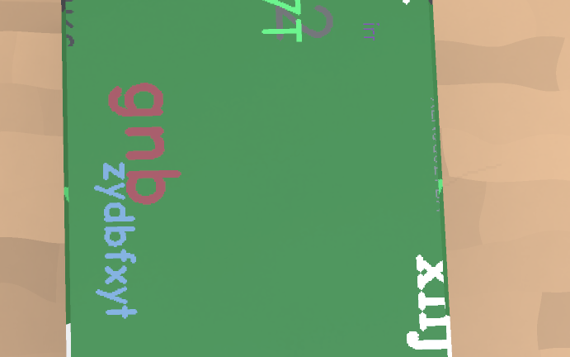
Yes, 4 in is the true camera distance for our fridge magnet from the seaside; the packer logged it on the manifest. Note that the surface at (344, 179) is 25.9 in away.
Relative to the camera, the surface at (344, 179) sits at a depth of 25.9 in.
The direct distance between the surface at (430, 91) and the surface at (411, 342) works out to 1.8 in.
